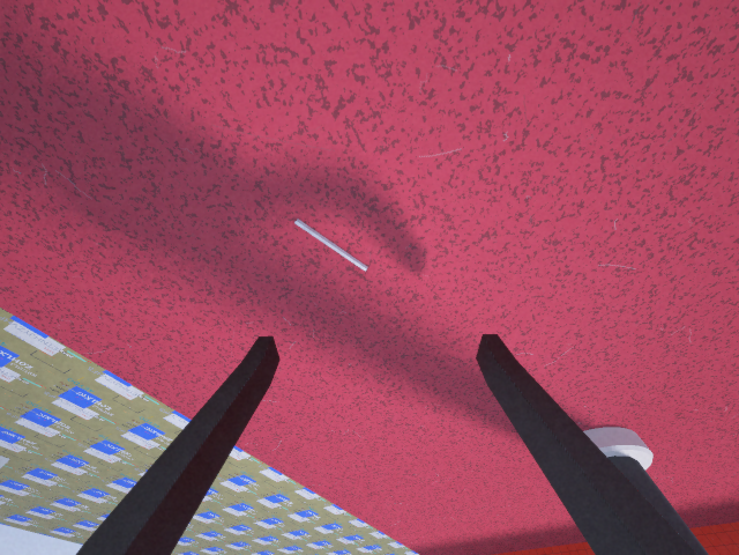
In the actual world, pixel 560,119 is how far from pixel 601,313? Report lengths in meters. 0.141m.
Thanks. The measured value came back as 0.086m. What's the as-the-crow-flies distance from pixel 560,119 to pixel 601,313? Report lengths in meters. 0.086m.
